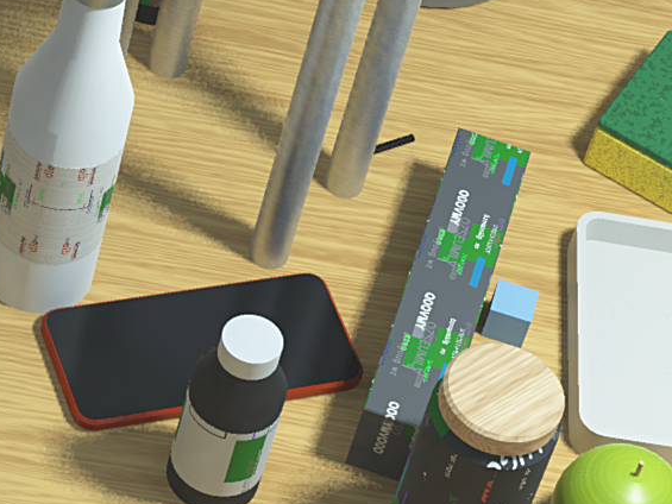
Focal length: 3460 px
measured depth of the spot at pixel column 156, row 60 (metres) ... 1.93
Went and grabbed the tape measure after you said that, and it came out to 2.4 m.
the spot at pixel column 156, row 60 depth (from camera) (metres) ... 2.4
